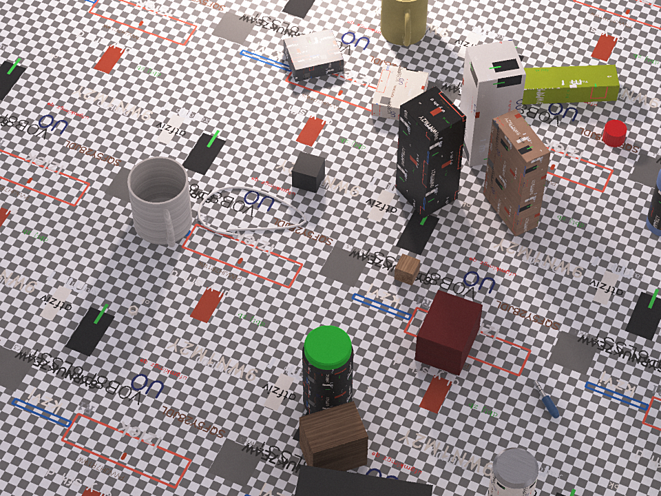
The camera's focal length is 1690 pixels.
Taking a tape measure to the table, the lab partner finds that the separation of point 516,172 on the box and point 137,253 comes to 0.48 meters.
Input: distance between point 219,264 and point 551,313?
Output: 0.41 meters
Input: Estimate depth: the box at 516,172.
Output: 2.04 meters
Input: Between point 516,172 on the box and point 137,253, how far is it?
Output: 0.48 meters
